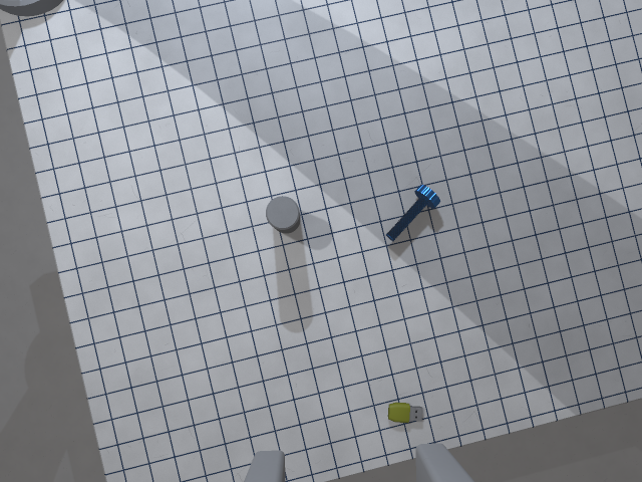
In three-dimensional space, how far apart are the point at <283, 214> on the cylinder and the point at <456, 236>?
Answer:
The distance is about 6.8 in.
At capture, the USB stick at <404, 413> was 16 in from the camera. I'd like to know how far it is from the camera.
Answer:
Based on your figure, 16 in.
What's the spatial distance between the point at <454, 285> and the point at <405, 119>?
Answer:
6.3 in
